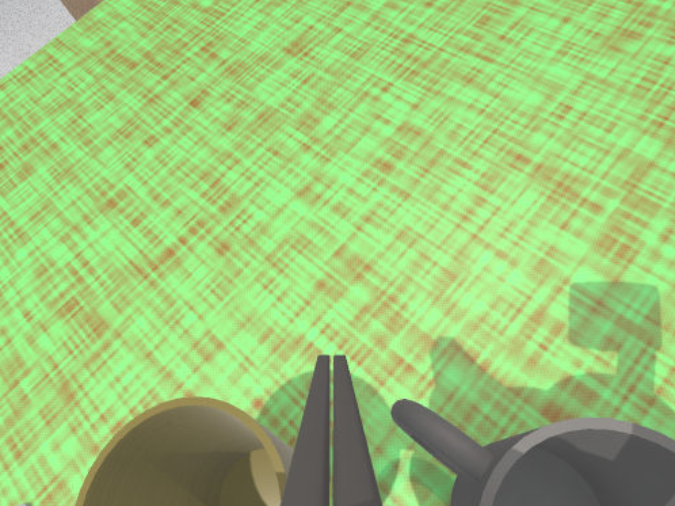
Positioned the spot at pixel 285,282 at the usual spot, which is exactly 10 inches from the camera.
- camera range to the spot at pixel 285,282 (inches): 10
